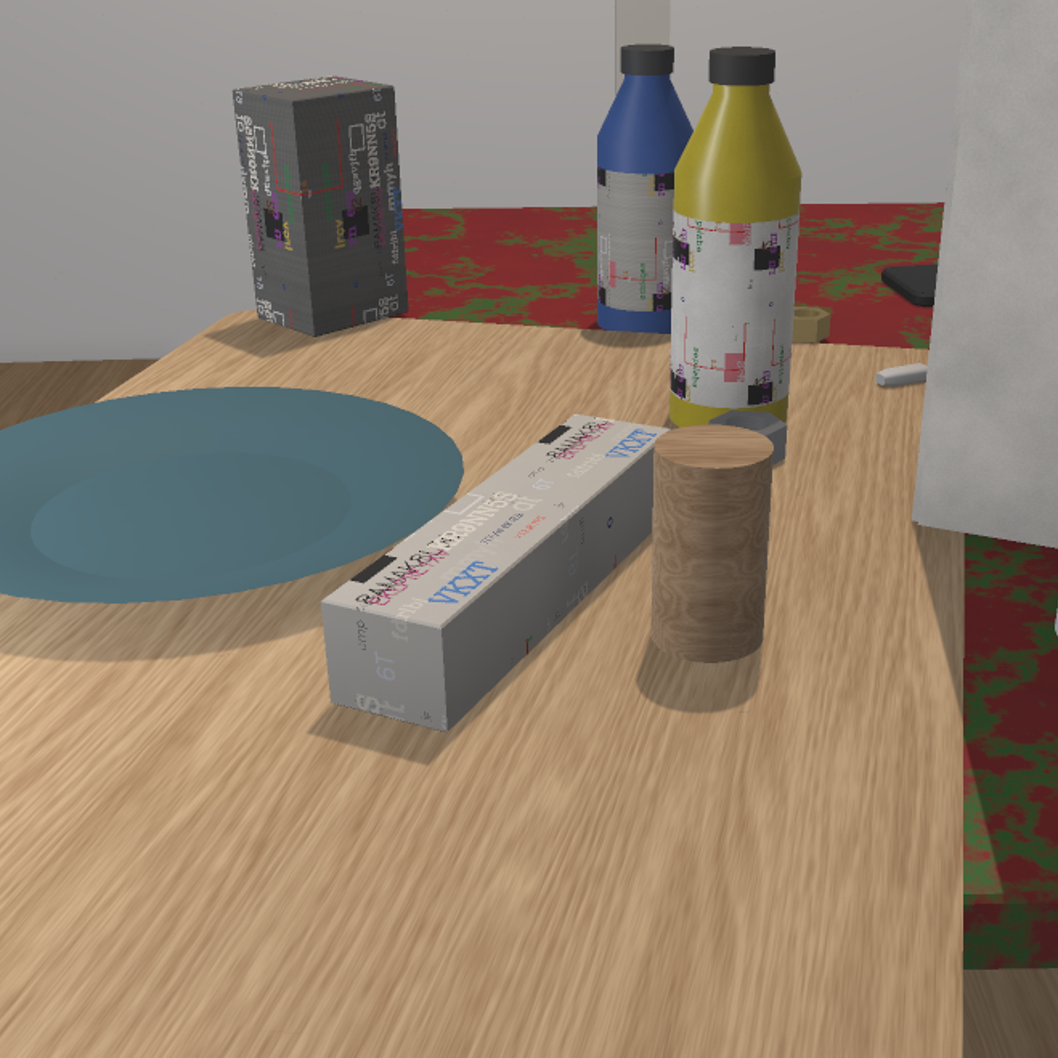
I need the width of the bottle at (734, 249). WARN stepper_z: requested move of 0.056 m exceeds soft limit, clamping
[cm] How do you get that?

Depth: about 69.7 cm
Endpoints: (672, 235), (796, 238)
Span in the image = sqrt((796 - 672)^2 + (238 - 235)^2) = 124 px
Focal length: about 1490 px
Actual span = depth * span in the image / focal length = 69.7 * 124 / 1490 = 5.8 cm
